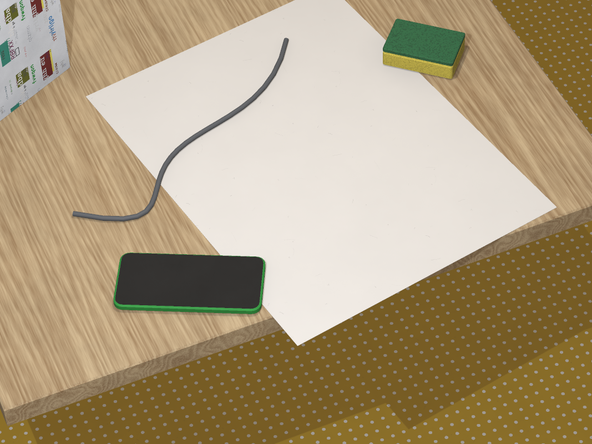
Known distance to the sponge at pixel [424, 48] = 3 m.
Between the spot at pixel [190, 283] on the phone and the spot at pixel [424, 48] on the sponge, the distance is 0.55 m.
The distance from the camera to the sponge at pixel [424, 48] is 3 m.
